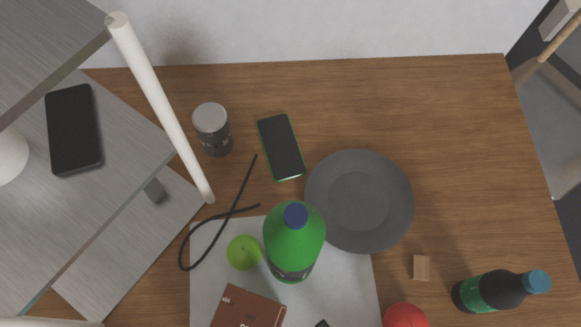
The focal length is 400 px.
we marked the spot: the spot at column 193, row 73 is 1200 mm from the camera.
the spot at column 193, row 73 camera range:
1200 mm
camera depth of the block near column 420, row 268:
961 mm
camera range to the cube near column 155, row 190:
991 mm
